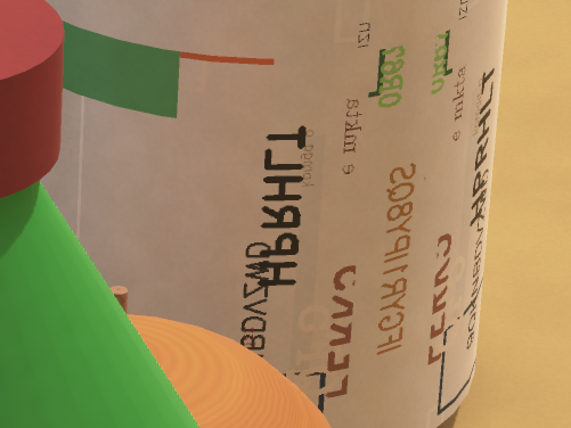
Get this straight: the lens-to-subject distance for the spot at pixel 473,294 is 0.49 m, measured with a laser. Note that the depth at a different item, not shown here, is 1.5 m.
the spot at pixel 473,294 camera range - 0.49 m
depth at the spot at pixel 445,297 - 0.48 m
